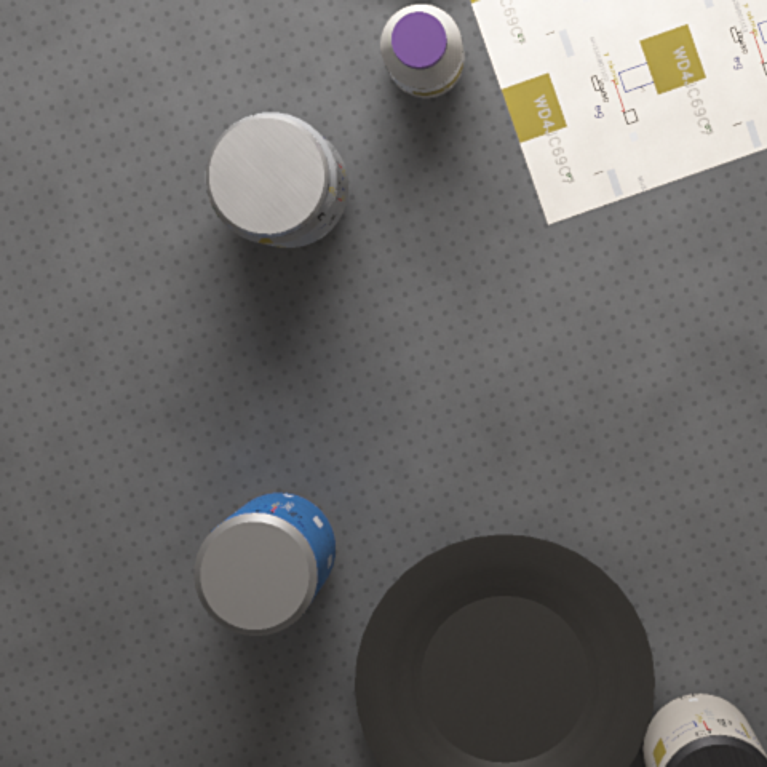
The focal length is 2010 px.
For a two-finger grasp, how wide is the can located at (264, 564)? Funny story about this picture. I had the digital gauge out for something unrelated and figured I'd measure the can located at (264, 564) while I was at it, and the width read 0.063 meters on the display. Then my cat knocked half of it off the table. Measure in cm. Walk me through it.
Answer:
Physical size = 6.3 cm (as stated)
No estimate is needed, so the answer is 6.3 cm.
